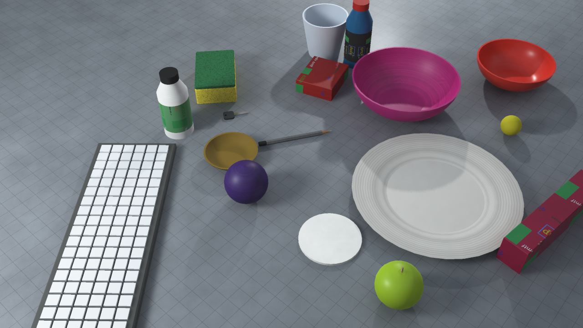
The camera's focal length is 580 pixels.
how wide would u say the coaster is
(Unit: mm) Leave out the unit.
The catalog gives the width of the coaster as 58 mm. 58
